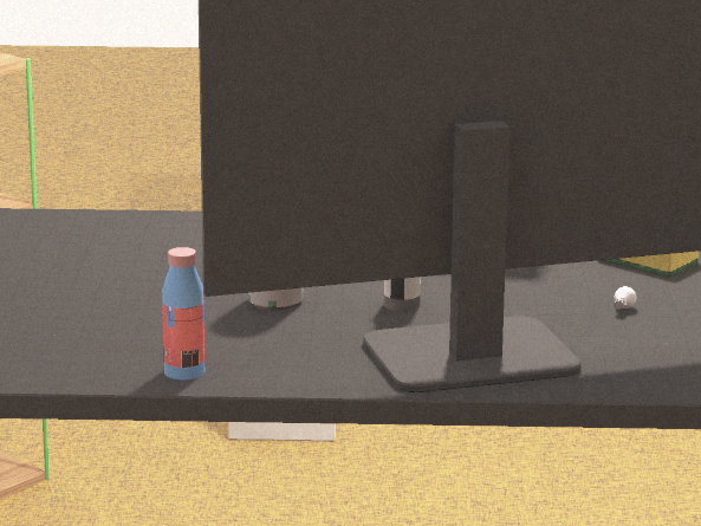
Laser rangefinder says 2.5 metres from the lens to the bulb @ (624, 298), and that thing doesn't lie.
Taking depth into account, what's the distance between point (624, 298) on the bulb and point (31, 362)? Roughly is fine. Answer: 0.7 metres
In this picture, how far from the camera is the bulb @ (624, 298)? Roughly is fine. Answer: The answer is 2.5 metres.
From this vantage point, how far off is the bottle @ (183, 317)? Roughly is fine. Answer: 2.3 metres from the camera.
